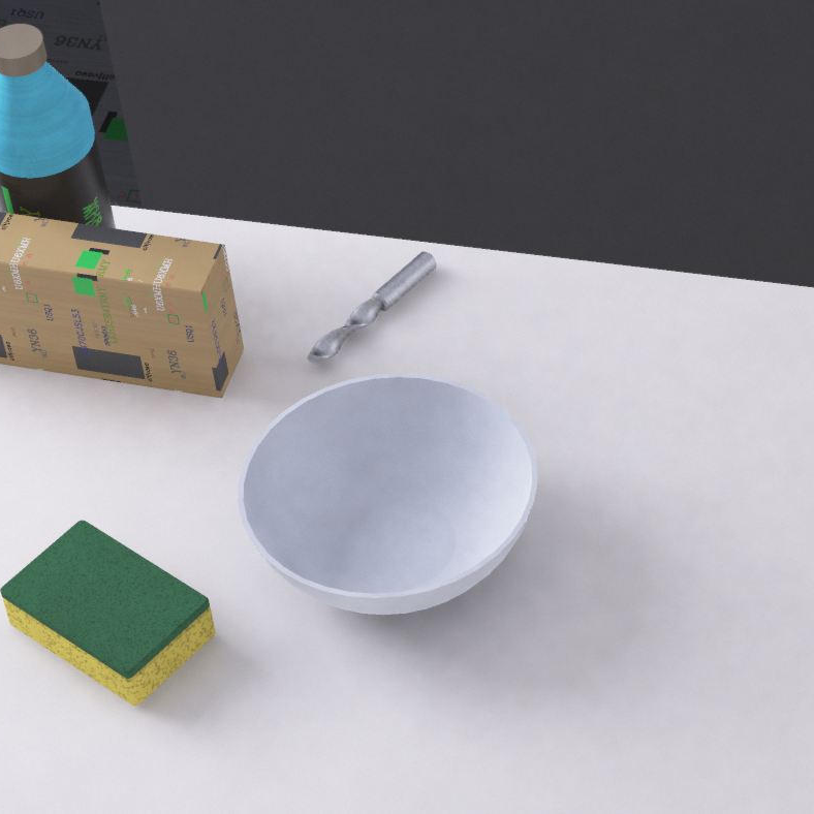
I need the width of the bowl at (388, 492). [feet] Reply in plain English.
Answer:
I'd estimate 0.5 ft.
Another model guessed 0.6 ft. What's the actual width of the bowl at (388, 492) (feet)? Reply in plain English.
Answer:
About 0.5 ft across.
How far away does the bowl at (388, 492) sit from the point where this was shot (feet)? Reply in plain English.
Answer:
Looks like 5.3 ft.
